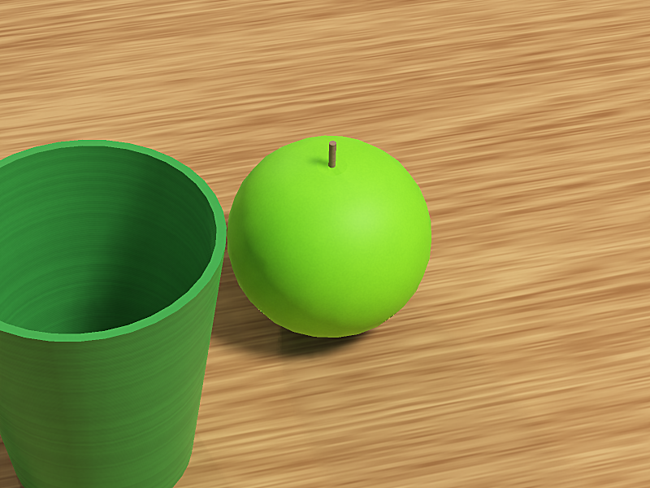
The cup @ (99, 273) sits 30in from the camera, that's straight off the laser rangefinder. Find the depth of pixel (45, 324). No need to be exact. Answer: 30in
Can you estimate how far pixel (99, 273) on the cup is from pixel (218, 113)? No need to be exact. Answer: 8in
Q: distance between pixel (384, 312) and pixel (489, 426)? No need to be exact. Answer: 3in
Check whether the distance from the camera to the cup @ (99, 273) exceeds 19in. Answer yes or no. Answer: Yes
